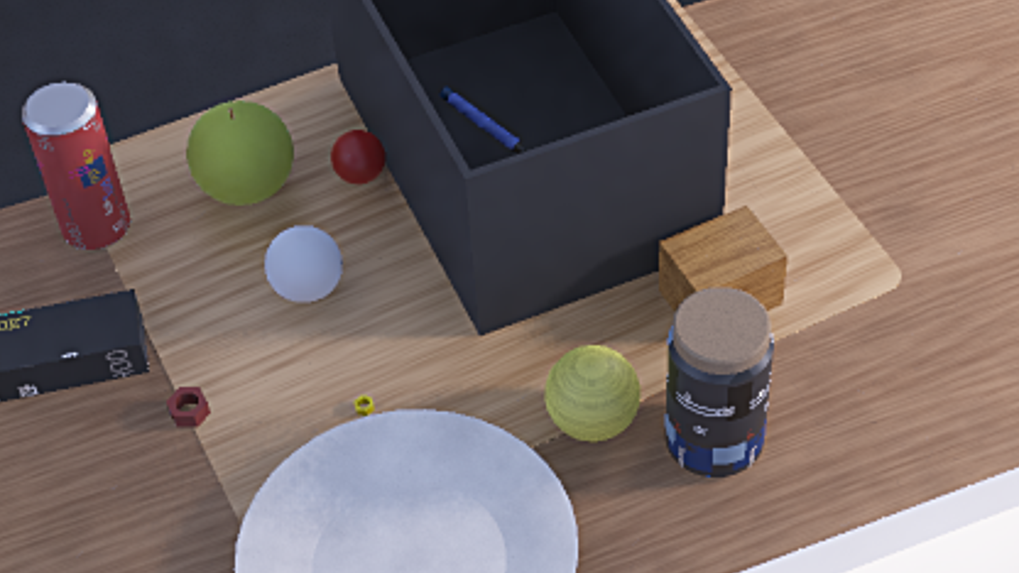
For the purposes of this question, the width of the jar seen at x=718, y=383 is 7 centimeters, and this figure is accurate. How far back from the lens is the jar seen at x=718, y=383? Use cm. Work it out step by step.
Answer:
True size = 7.0 cm (your figure)
Opposite edges: (667, 382), (770, 382)
Apparent size = 770 - 667 = 103 px
Focal length ≈ 1910 px
Depth = focal length · true size / apparent size = 1910 · 7.0 / 103 = 129.8 cm
